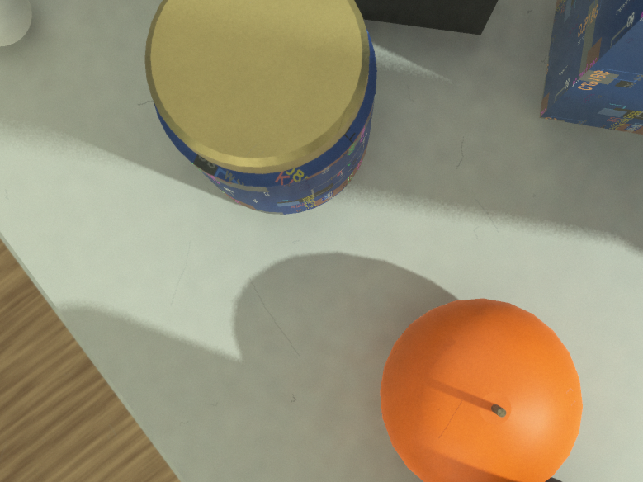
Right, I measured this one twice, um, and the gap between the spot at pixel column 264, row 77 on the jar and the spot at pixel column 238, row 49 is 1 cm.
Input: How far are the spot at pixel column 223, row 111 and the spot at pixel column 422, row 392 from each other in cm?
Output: 9.8 cm
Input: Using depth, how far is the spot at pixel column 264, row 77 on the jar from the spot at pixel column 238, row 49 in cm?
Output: 1 cm
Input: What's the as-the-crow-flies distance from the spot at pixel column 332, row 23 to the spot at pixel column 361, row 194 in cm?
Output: 9.8 cm
